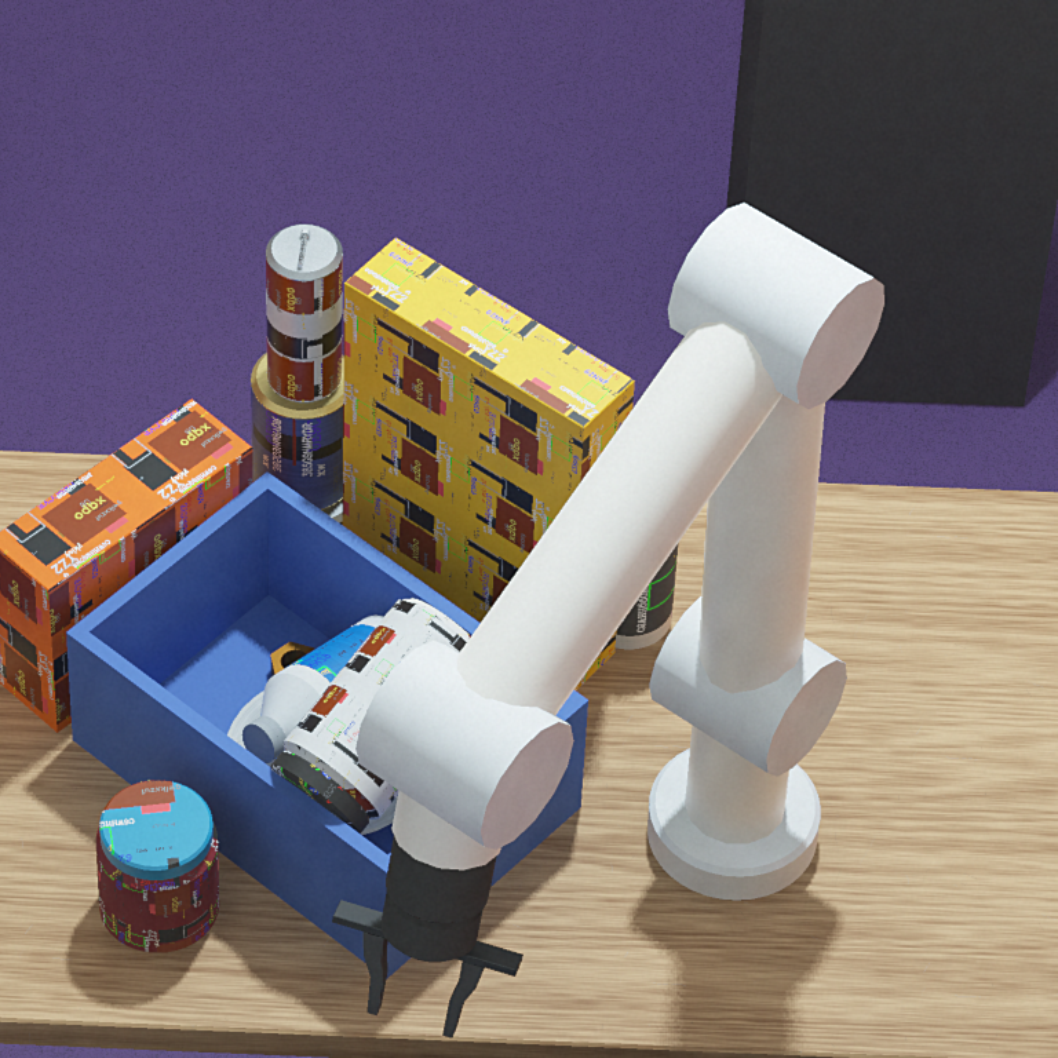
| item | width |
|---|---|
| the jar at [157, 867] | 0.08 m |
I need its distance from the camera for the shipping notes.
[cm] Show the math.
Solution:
True size = 8.0 cm (from the question)
Opposite edges: (97, 869), (218, 863)
Apparent size = √((218 − 97)² + (869 − 863)²) = 121 px
Focal length ≈ 5010 px
Depth = focal length × true size / apparent size = 5010 × 8.0 / 121 = 331.2 cm
